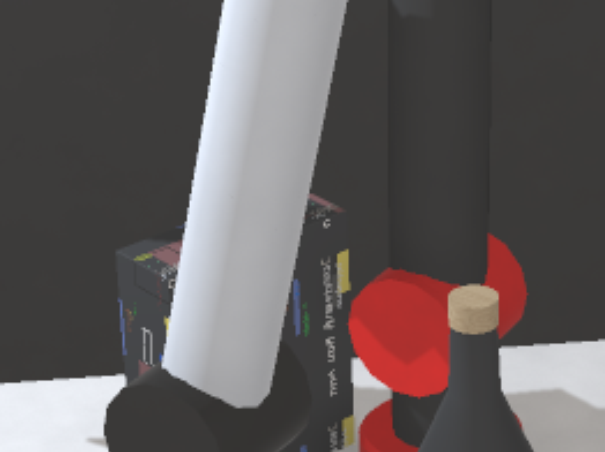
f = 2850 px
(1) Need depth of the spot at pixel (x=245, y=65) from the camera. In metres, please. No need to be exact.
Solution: 1.7 metres
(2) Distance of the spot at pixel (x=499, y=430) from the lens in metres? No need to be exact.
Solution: 1.7 metres
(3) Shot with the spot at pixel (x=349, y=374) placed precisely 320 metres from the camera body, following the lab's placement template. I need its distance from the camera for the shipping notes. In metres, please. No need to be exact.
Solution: It looks closer to 2.1 metres, so I'd double-check that 320 metres.
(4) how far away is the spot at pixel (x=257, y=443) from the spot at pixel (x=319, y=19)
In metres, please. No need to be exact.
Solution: 0.3 metres
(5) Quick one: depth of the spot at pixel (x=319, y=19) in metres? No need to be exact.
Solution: 1.7 metres
